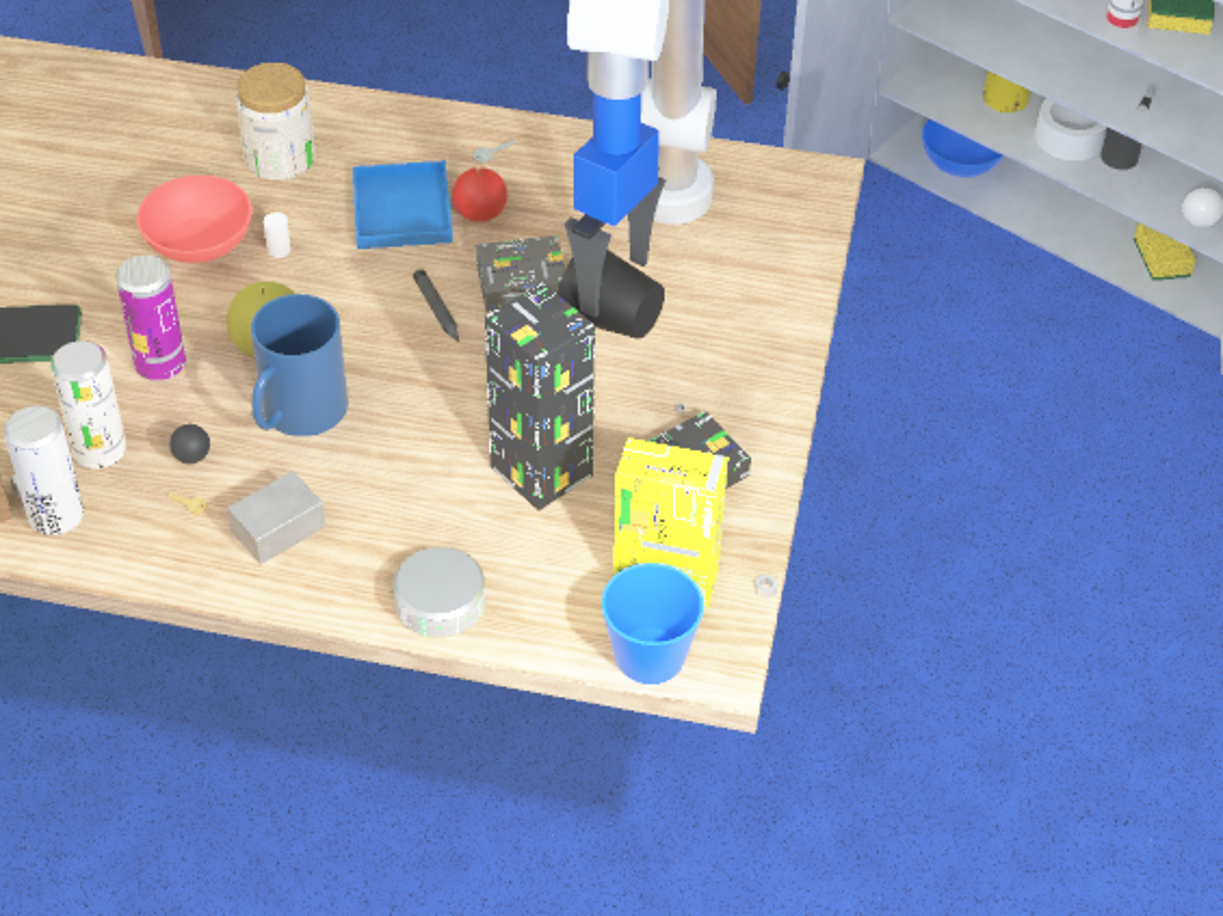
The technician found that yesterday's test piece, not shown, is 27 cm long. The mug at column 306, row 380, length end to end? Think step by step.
Distance ≈ 216.2 cm
Edges: (299, 295), (299, 436)
Apparent span = 436 - 295 = 141 px
Focal length ≈ 2190 px
Physical span = distance · apparent span / focal length = 216.2 · 141 / 2190 = 13.9 cm
